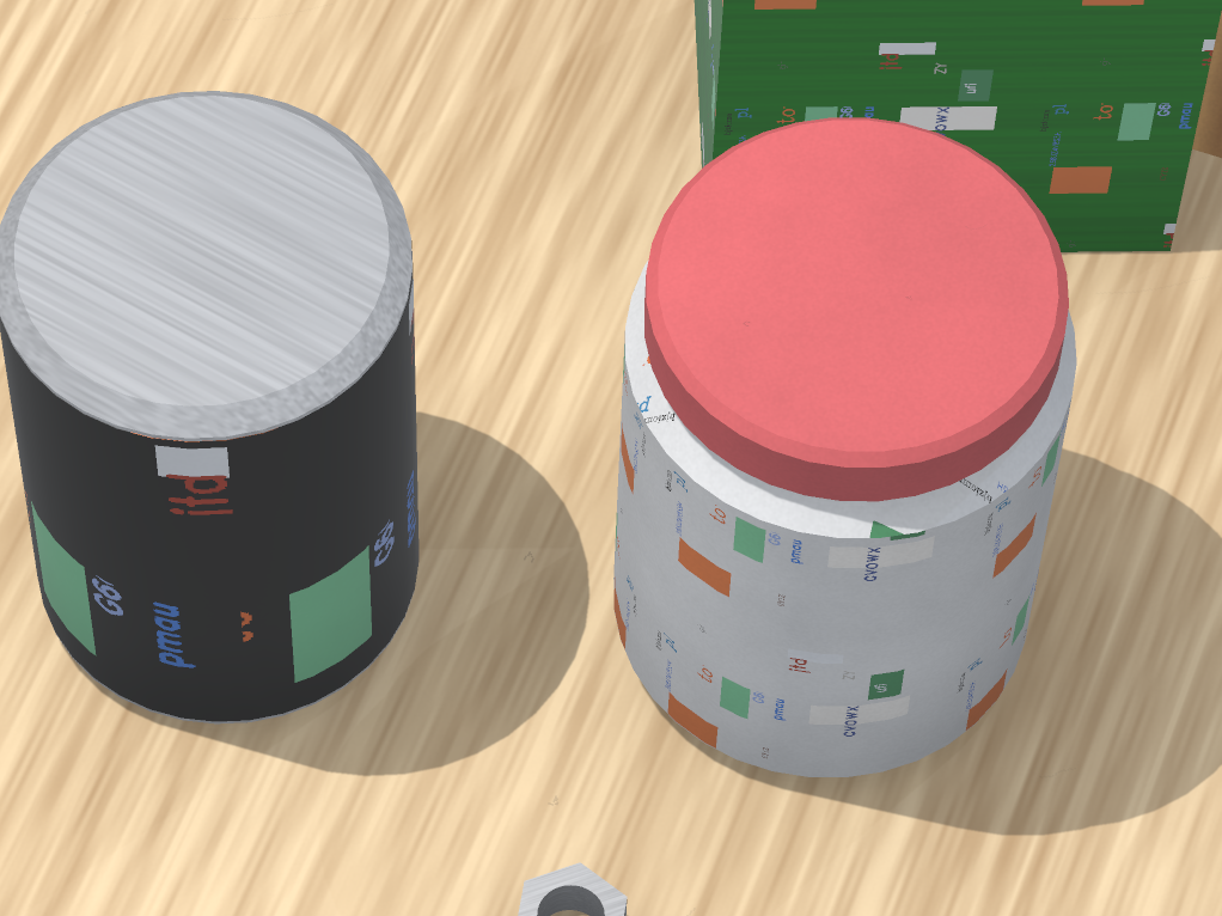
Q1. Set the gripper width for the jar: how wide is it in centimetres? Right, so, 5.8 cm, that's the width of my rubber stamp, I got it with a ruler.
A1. About 7.7 cm

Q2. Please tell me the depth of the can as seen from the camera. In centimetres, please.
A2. About 83.7 cm

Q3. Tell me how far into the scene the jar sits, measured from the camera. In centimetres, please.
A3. About 82.7 cm

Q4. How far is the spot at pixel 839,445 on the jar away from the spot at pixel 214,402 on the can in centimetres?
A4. About 10.7 cm

